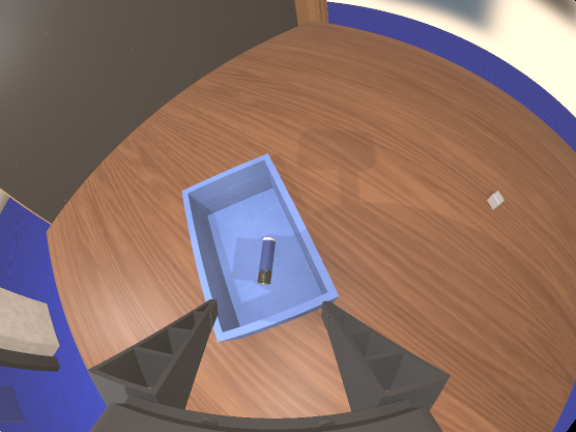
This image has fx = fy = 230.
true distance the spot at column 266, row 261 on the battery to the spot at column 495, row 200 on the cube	32.9 cm
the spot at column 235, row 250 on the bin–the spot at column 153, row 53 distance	53.1 cm
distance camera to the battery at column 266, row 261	24 cm
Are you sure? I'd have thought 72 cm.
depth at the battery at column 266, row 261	24 cm
